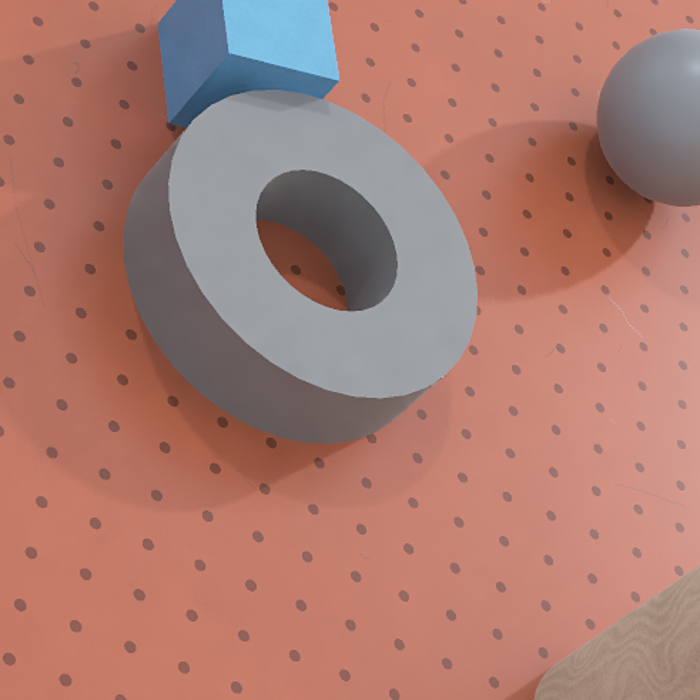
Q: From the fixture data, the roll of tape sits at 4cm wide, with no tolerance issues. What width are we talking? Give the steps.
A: Physical span: about 4.0 cm (given)
So the width is 4.0 cm.
